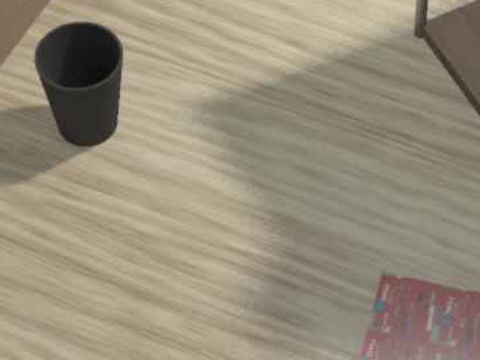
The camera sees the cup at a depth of 1.94 m.
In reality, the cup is 0.07 m wide.
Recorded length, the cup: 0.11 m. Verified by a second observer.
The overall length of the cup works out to 0.11 m.
